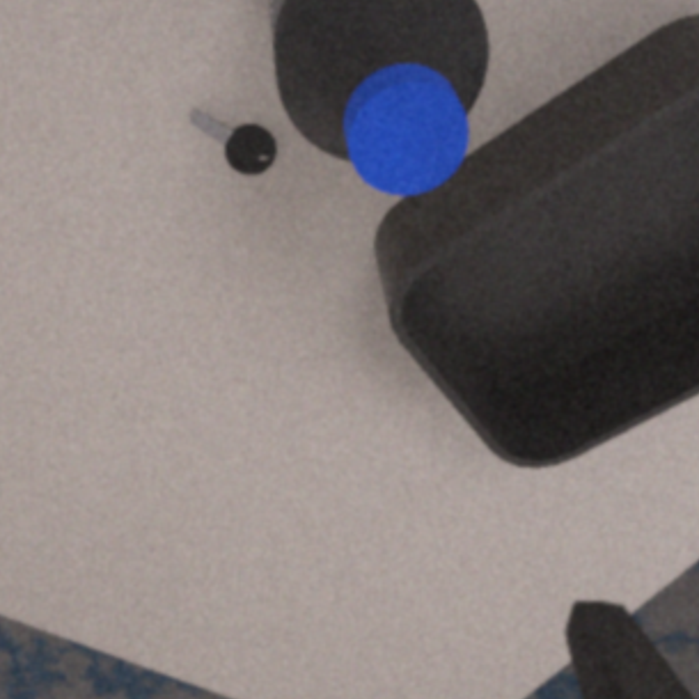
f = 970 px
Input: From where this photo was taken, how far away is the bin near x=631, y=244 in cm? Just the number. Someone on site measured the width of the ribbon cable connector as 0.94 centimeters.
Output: 48.2
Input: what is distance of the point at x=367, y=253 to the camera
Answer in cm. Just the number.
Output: 47.4
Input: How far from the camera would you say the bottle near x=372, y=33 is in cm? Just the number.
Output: 26
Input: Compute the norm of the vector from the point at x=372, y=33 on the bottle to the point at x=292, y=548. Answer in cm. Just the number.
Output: 38.8
